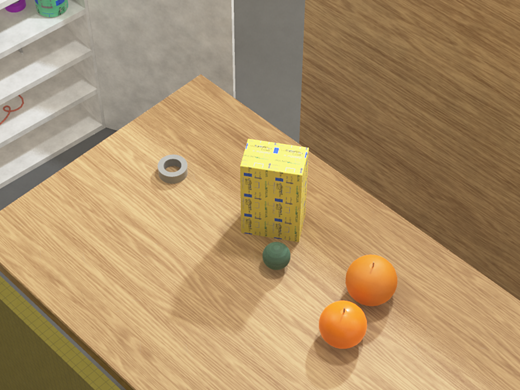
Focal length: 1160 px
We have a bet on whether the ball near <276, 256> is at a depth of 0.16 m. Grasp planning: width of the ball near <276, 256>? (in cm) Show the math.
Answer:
Depth ≈ 188.7 cm
Edges: (266, 265), (286, 246)
Apparent span = √((286 − 266)² + (265 − 246)²) = 28 px
Real span = depth × apparent span / focal length = 188.7 × 28 / 1160 = 4.6 cm
